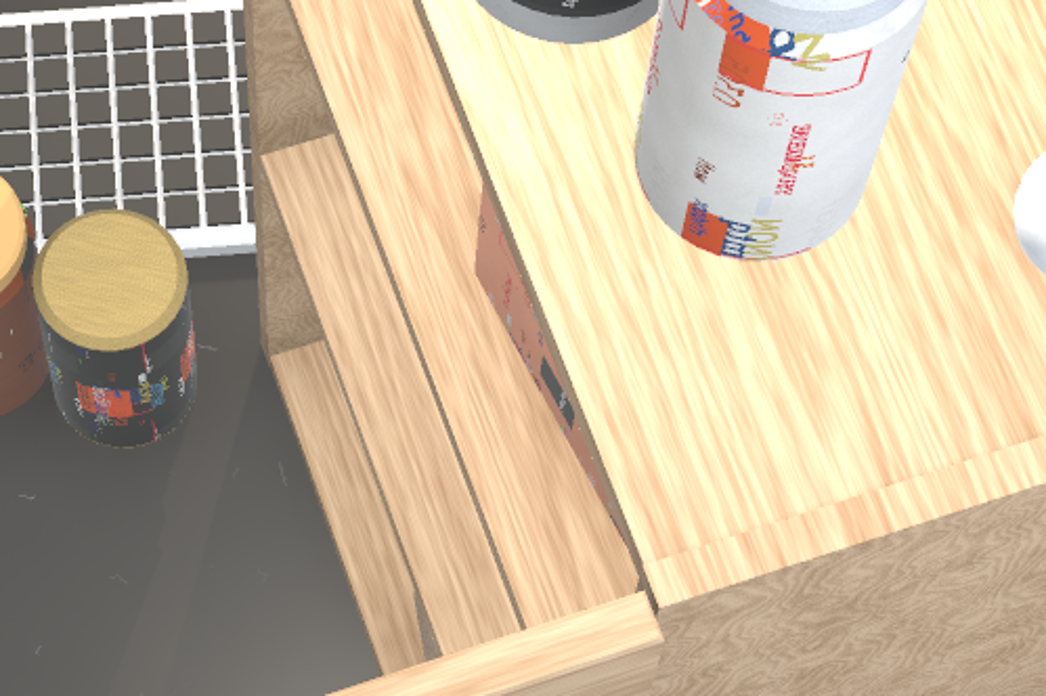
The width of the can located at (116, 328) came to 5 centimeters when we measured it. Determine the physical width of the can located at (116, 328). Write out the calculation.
Actual size = 5.0 cm (your figure)
No estimate is needed, so the answer is 5.0 cm.
